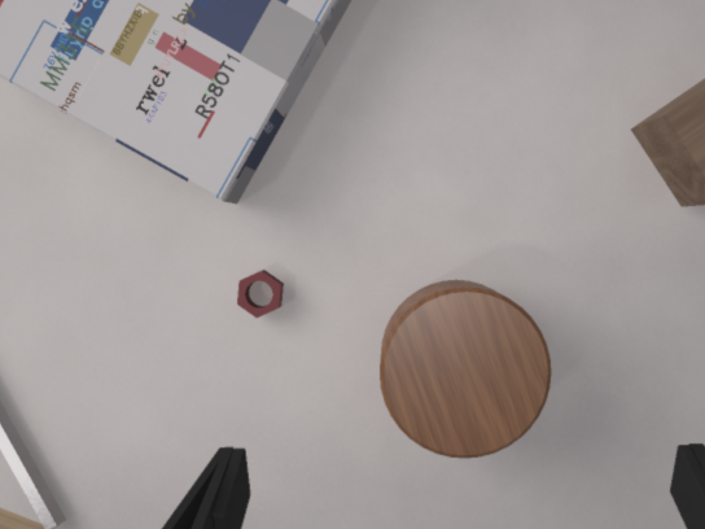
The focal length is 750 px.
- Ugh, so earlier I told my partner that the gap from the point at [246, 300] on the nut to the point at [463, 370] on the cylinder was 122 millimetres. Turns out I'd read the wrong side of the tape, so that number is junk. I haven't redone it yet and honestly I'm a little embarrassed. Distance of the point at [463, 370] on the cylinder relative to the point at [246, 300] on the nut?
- Roughly 72 millimetres
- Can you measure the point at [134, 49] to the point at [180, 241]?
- Roughly 59 millimetres
